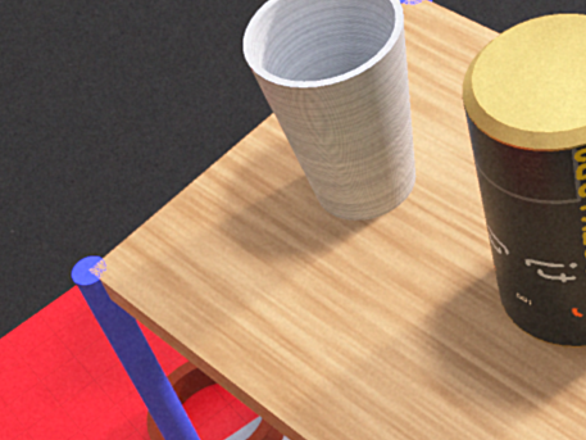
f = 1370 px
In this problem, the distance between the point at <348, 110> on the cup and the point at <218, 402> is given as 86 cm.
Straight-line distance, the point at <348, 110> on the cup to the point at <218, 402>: 86 cm.
